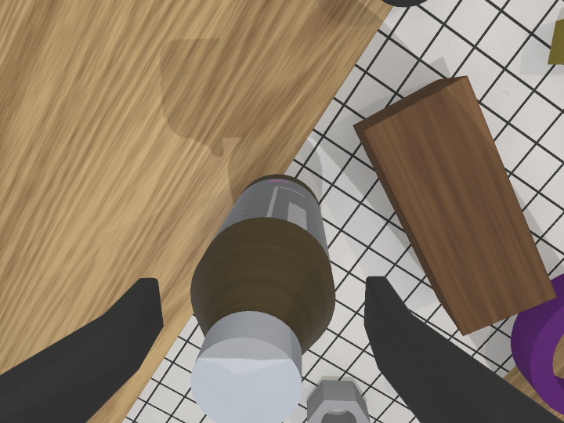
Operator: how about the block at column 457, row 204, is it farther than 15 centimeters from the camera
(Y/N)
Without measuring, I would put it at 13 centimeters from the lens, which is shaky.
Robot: Y
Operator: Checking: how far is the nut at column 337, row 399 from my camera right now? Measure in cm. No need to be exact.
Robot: Approx. 27 centimeters
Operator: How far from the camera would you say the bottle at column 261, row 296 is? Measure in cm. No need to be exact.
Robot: Approx. 12 centimeters
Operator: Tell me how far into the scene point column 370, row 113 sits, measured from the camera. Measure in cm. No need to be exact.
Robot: Approx. 23 centimeters
